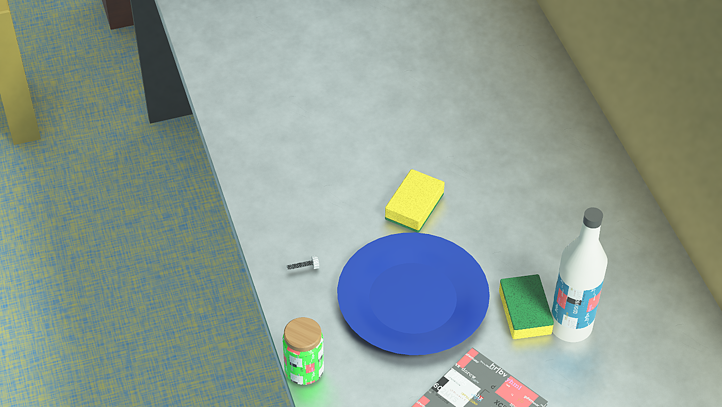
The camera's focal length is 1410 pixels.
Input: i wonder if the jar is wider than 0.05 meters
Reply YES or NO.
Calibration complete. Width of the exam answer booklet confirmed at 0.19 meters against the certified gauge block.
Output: YES
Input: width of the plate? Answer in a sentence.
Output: Width-wise, the plate comes in at 0.27 meters.
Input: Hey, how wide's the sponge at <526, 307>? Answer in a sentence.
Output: The physical width of the sponge at <526, 307> comes out to 0.08 meters.
